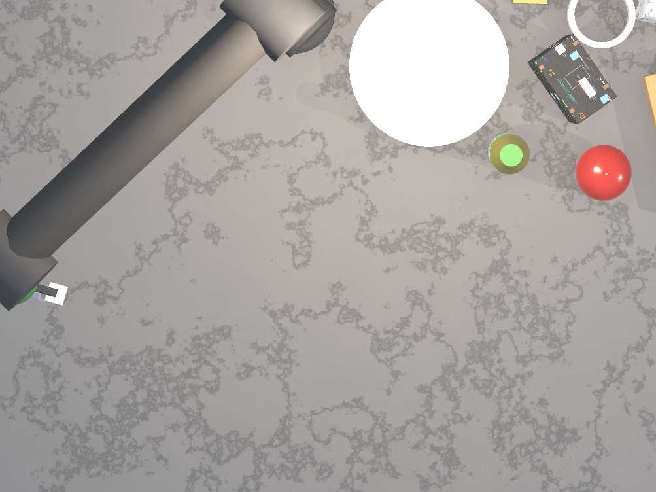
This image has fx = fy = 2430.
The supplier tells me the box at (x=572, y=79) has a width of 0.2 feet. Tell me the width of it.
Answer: 0.2 feet.
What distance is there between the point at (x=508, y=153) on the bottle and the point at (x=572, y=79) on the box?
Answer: ~0.4 feet.
